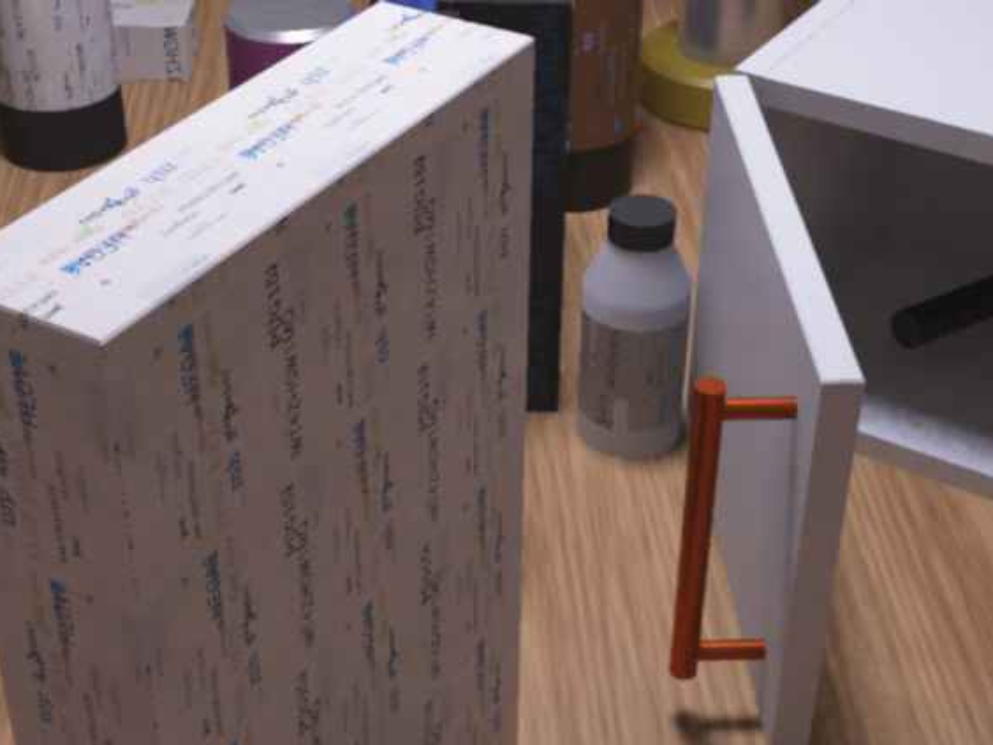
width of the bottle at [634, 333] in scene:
4.8 cm
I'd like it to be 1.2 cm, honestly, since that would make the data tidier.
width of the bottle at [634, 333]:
4.8 cm
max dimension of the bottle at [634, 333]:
12.3 cm
